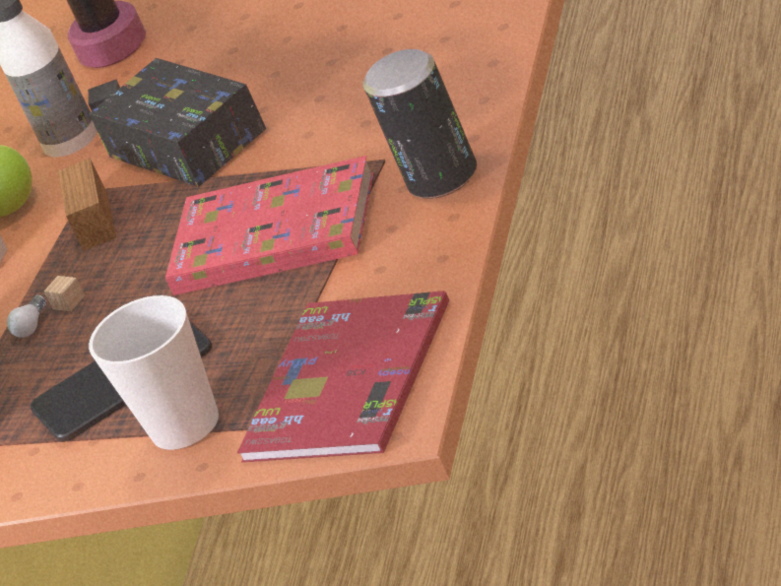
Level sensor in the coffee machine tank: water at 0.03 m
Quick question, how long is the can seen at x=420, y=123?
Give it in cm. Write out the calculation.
Distance from the camera ≈ 312.4 cm
Endpoints: (390, 54), (450, 193)
Size in pixels = sqrt((450 - 390)^2 + (193 - 54)^2) = 151 px
Focal length ≈ 3560 px
Real size = distance from the camera * size in pixels / focal length = 312.4 * 151 / 3560 = 13.3 cm
